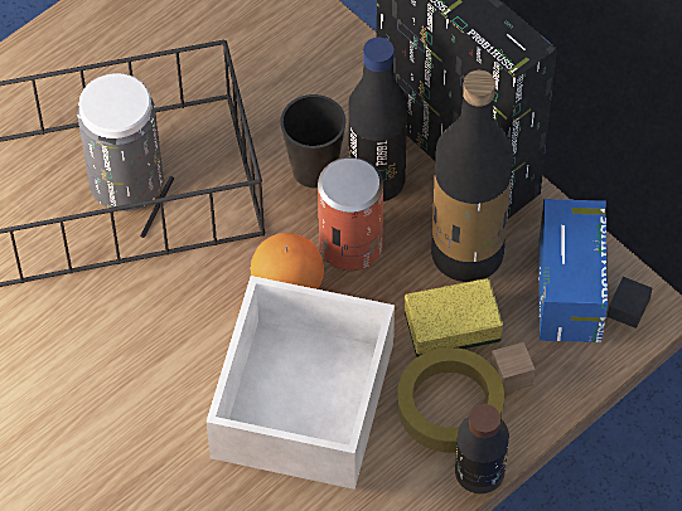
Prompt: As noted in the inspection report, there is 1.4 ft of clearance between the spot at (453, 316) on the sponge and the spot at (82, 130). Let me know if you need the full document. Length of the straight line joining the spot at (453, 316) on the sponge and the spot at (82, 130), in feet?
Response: 1.4 ft.

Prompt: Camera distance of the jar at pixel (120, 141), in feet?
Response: 8.3 ft.

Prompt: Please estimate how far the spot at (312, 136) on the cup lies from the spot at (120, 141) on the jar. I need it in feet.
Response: 0.8 ft.

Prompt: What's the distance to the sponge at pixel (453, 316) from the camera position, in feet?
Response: 8.3 ft.

